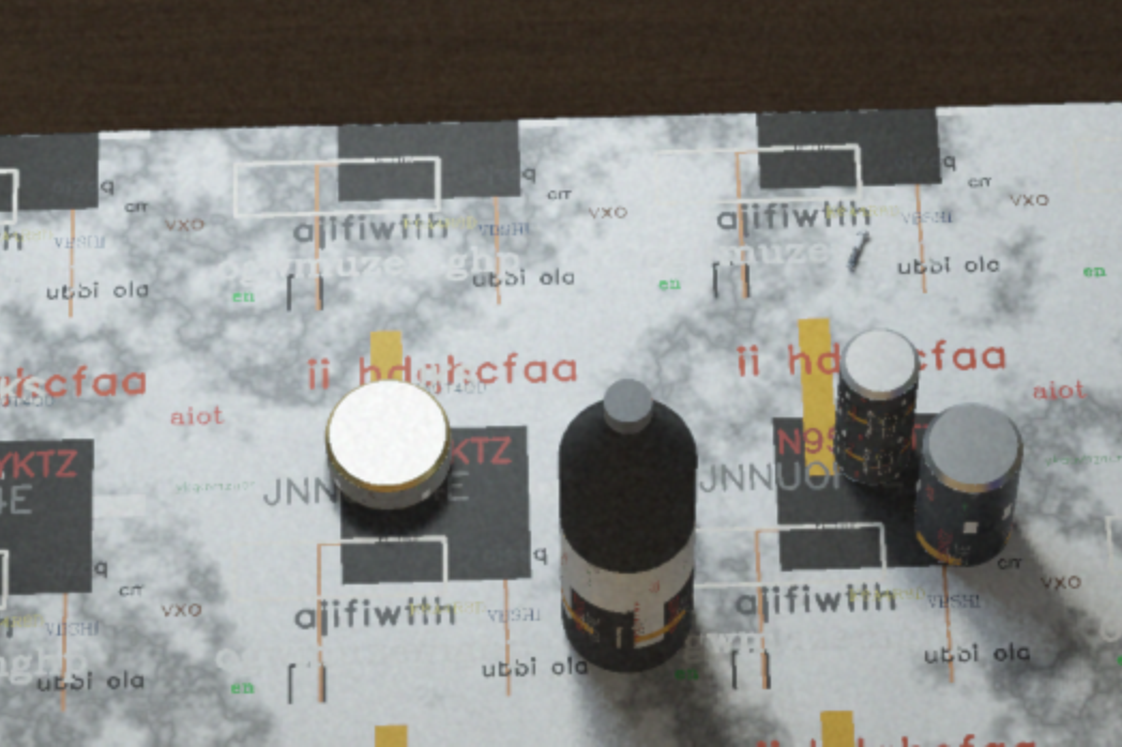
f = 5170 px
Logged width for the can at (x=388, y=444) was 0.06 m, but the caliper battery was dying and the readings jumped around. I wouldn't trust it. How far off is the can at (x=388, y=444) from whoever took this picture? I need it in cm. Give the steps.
True size ≈ 8.3 cm
Edge pixels: (326, 444), (450, 444)
Size in pixels = 450 - 326 = 124 px
Distance from the camera = focal length · true size / size in pixels = 5170 · 8.3 / 124 = 346.1 cm
